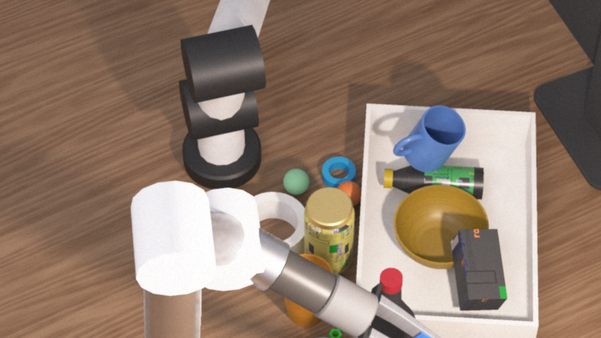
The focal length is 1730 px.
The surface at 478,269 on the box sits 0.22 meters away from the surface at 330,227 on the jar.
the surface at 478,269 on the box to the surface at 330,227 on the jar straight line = 0.22 meters
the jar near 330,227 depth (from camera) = 2.47 meters
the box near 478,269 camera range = 2.47 meters
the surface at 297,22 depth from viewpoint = 2.87 meters
